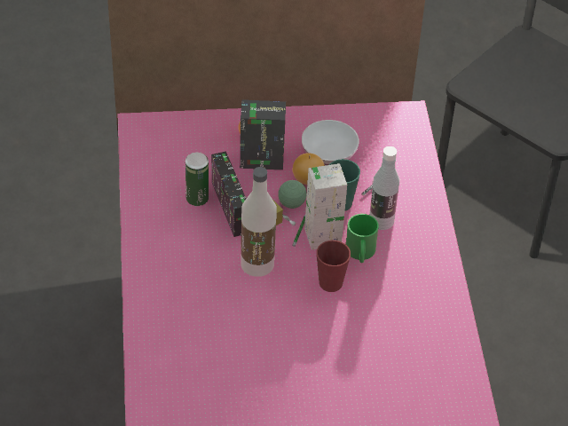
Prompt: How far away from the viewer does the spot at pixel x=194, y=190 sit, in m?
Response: Approx. 3.35 m

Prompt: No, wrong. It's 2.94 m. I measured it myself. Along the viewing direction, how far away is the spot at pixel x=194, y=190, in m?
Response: 2.94 m

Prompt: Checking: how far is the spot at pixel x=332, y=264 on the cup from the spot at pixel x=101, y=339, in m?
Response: Approx. 1.03 m

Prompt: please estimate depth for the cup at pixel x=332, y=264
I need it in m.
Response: Approx. 2.85 m

